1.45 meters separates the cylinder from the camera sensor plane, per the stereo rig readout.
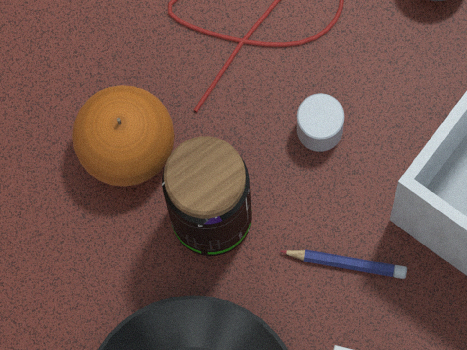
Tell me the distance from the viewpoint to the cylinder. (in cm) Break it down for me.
Distance from the camera ≈ 145.0 cm, as given
So the depth is 145.0 cm.
